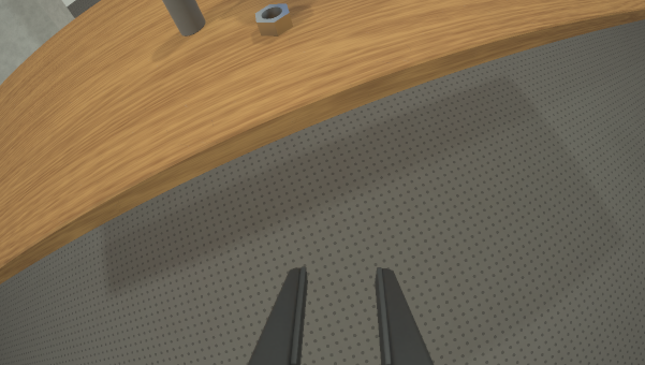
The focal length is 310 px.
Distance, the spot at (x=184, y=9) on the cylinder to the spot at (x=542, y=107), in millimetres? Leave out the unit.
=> 1421
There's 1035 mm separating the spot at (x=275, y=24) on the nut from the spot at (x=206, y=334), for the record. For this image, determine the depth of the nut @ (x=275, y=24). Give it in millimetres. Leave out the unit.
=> 260
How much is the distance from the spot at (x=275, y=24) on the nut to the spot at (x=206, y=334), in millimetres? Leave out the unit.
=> 1035
